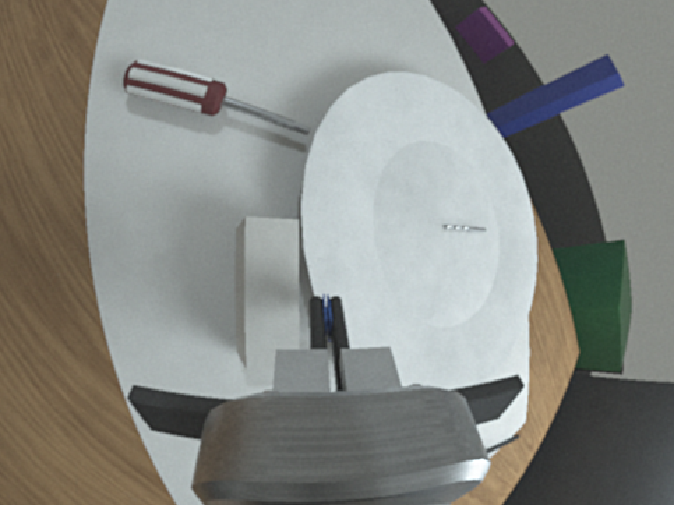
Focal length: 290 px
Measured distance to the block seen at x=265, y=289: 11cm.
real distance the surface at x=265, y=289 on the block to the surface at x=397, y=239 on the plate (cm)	9.2
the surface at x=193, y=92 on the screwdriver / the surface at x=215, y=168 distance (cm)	4
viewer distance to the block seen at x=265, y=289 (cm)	11
